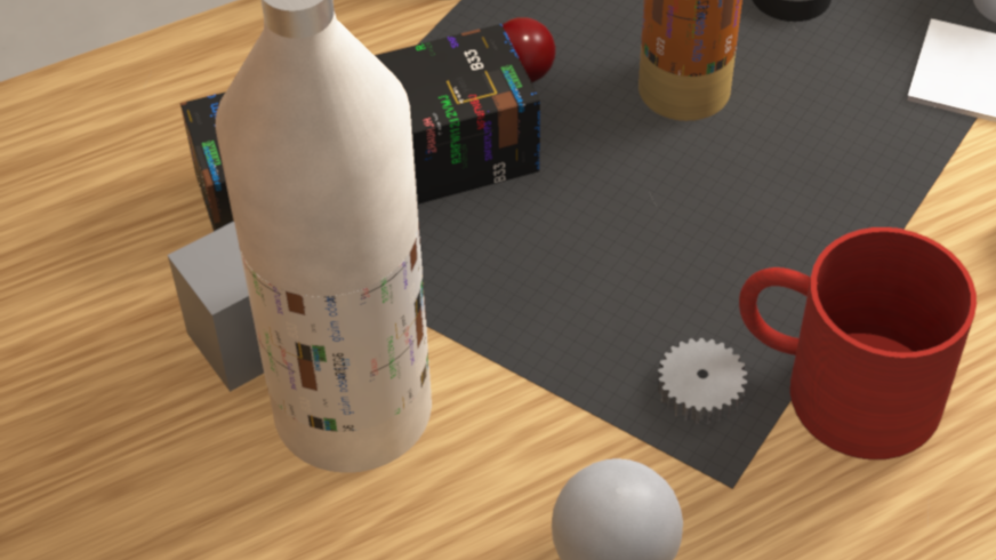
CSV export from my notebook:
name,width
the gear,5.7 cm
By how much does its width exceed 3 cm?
2.7 cm
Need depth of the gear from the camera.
112.5 cm
